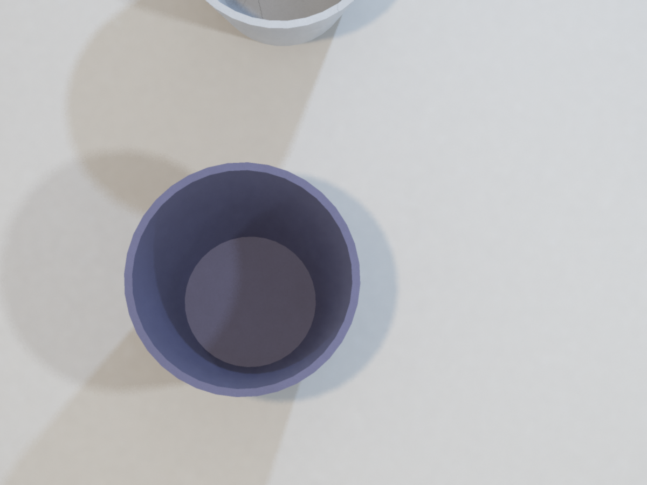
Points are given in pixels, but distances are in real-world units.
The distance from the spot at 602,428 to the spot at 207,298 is 17.6 cm.
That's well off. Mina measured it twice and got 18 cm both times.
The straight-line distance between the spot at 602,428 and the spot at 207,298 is 18 cm.
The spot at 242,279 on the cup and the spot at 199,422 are 6.4 cm apart.
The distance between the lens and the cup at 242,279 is 75 cm.
